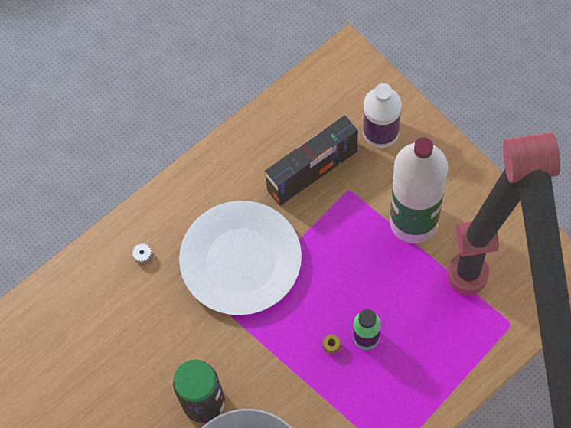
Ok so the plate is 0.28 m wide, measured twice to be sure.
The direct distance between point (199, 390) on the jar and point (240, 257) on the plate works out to 0.42 m.
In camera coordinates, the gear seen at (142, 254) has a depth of 3.03 m.
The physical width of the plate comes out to 0.28 m.
